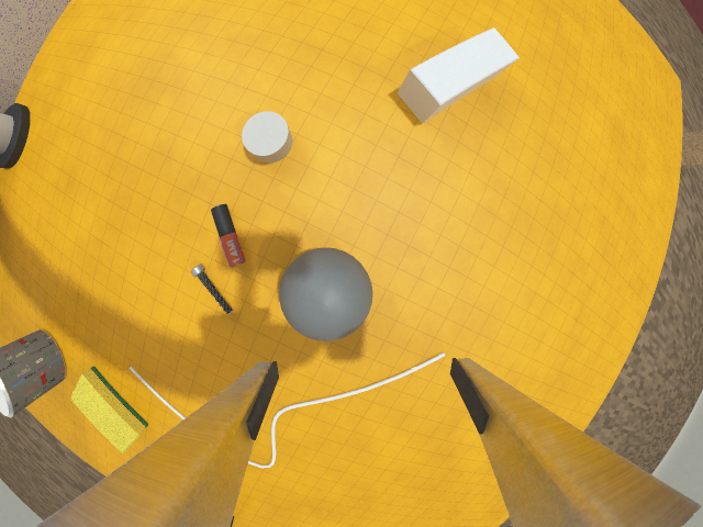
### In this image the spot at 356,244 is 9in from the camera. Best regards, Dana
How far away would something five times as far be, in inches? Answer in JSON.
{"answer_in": 45}

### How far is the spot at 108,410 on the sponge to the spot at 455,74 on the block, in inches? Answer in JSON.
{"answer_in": 17.2}

